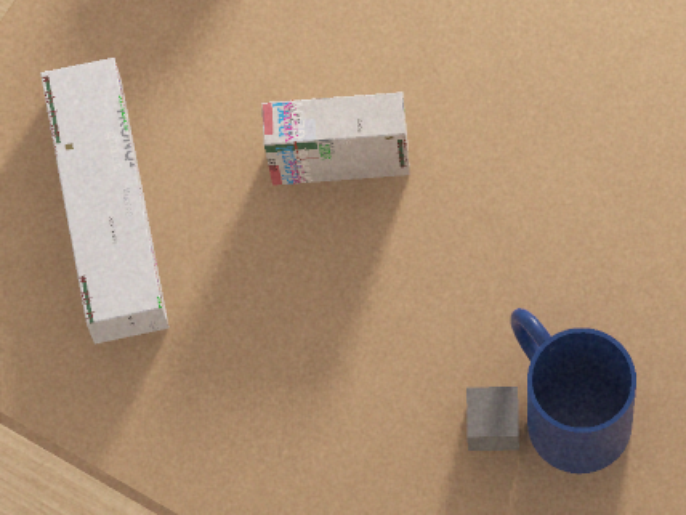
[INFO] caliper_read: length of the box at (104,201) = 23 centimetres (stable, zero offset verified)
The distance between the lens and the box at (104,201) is 266 centimetres.
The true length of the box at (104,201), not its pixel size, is 23 centimetres.
